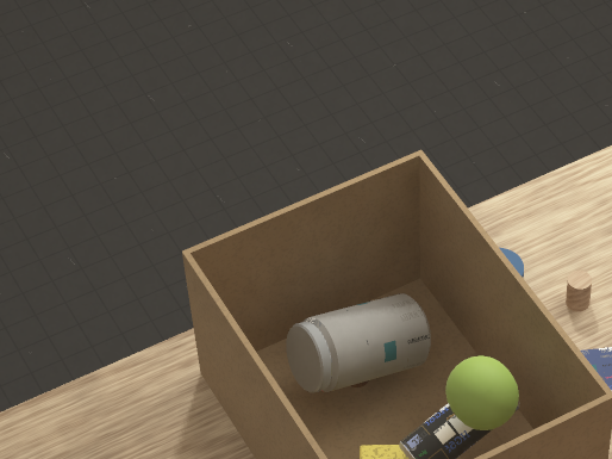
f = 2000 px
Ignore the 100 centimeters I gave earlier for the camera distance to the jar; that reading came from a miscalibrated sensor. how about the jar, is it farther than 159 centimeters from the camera yes
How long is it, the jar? 16 centimeters
